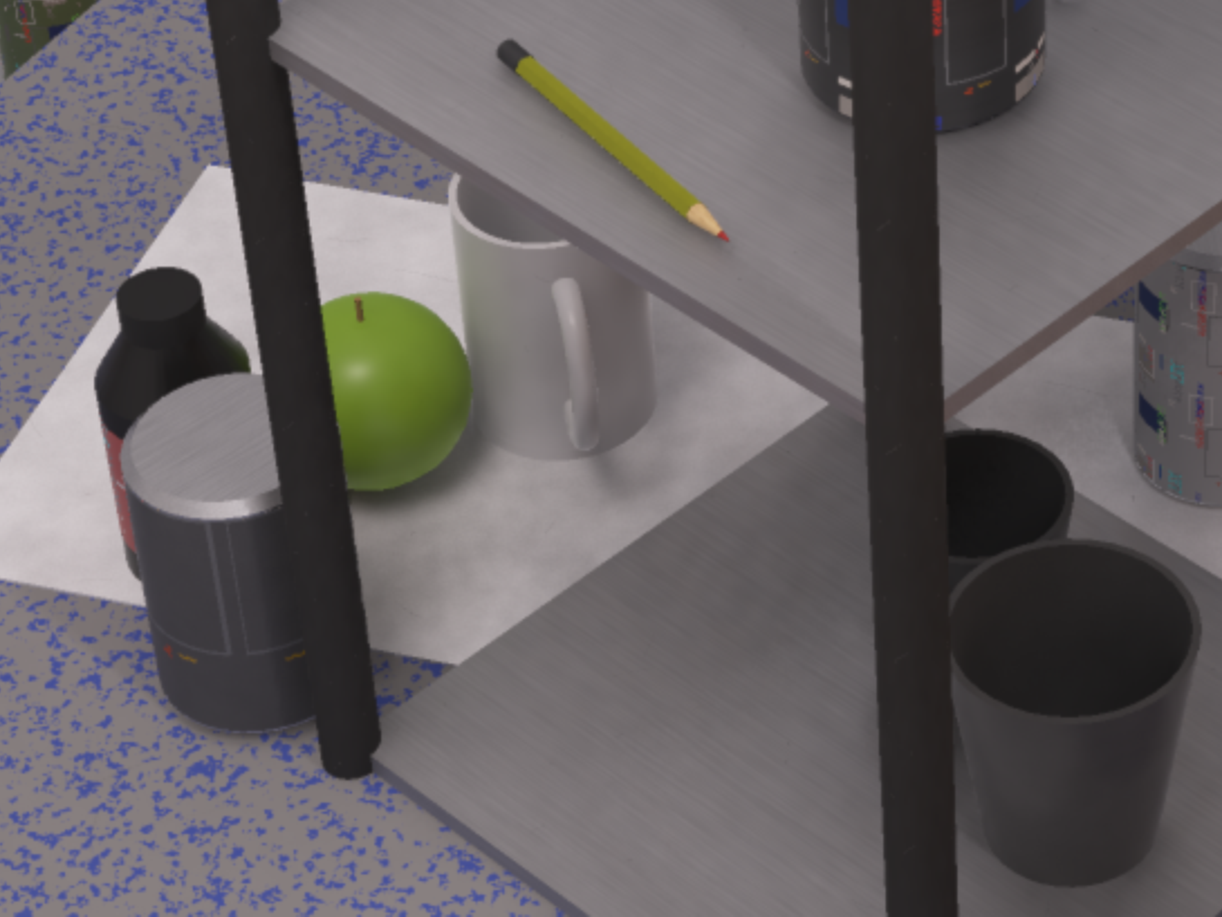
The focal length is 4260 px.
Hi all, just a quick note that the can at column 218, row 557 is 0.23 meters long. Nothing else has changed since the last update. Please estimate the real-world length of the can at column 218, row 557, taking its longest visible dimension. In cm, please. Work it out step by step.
Actual span = 23.0 cm, as given
So the length is 23.0 cm.
